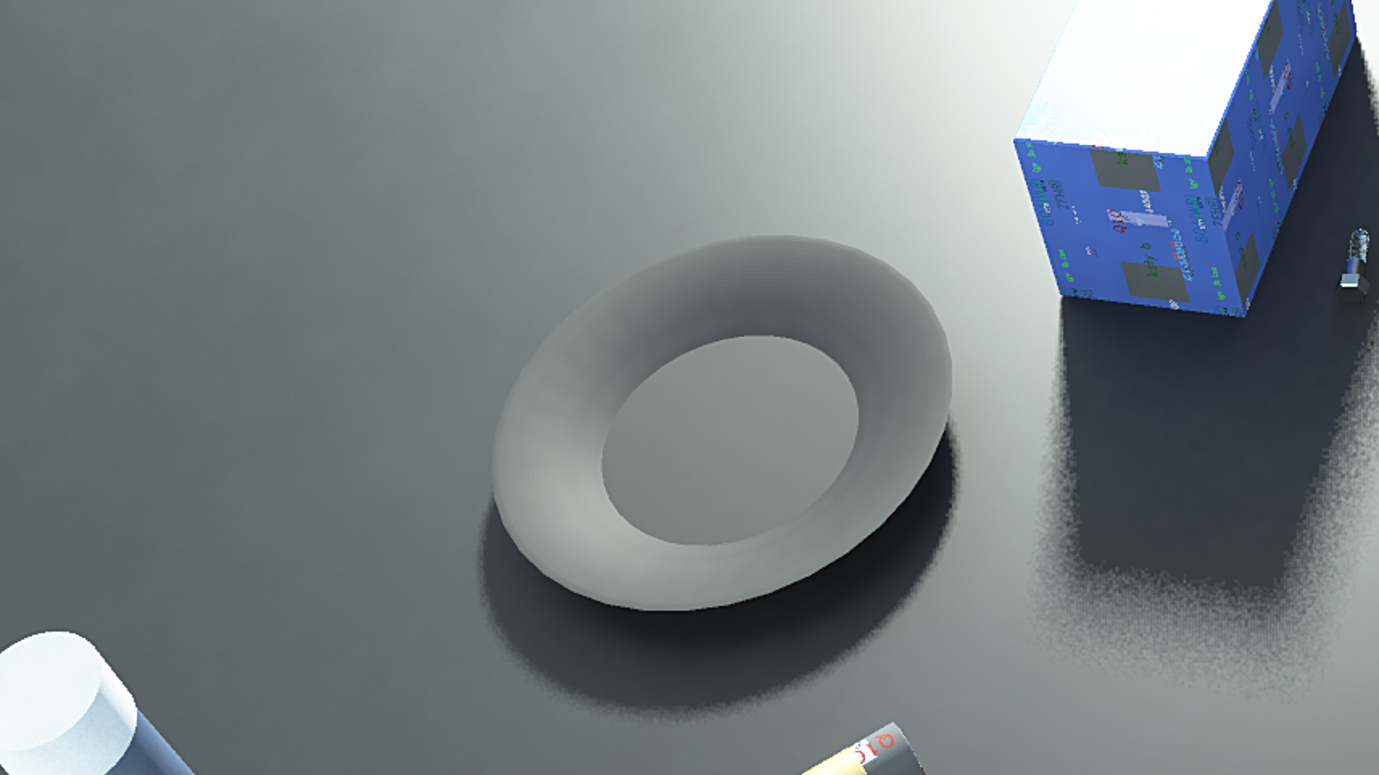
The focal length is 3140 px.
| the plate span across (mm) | 158 |
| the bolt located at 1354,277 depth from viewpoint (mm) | 1011 |
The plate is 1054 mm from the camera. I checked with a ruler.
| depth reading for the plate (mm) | 1054 |
